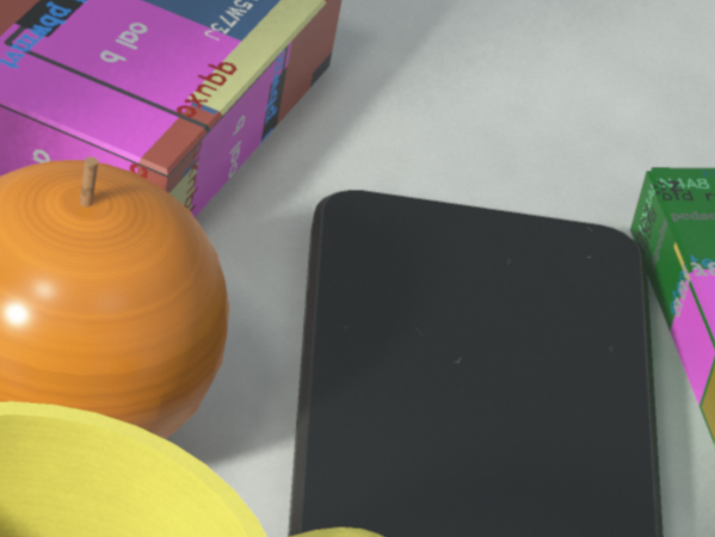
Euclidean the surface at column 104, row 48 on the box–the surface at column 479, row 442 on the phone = 126 mm
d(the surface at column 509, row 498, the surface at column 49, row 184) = 110 mm
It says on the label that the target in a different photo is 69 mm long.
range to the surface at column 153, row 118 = 641 mm
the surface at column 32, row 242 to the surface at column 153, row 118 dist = 87 mm
